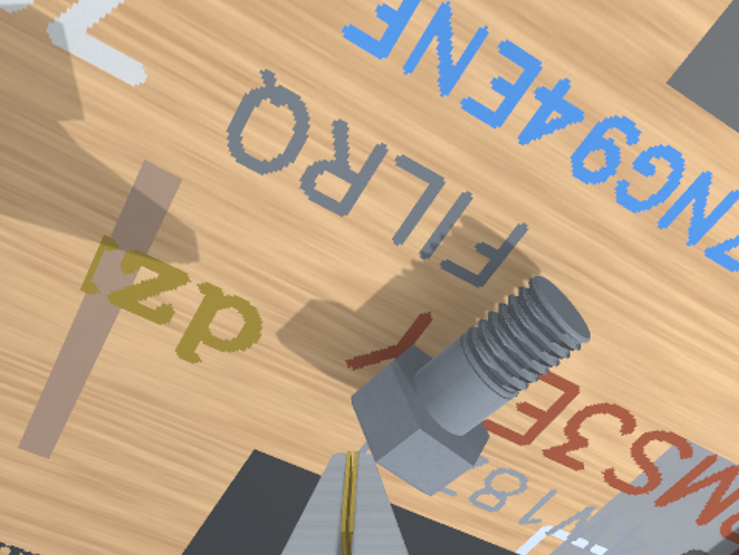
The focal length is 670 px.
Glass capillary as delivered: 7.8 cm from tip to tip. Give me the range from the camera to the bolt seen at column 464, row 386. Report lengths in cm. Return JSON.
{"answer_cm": 15.5}
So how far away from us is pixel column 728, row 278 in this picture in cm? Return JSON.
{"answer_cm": 16.6}
